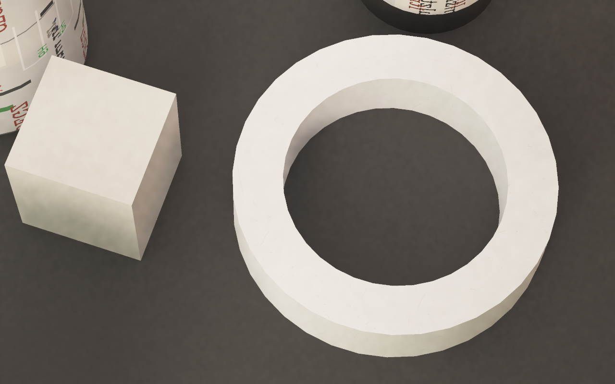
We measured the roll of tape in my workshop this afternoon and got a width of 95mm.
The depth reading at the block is 523mm.
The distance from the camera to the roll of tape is 564mm.
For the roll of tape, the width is 95mm.
